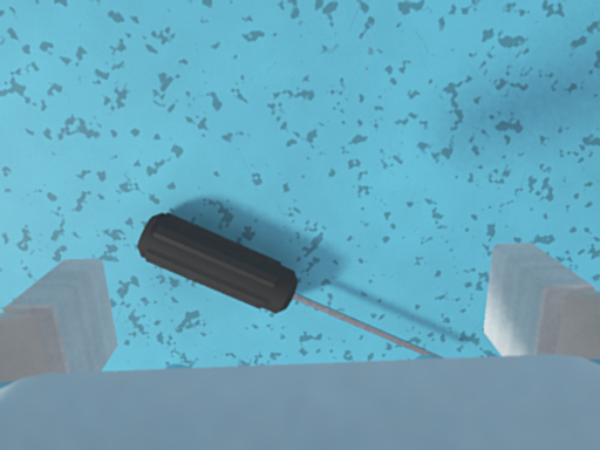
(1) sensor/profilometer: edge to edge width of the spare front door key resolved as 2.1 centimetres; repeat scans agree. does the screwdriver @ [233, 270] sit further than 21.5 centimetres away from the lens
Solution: no
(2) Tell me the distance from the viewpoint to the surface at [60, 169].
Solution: 19.4 centimetres
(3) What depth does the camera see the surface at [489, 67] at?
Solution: 18.4 centimetres
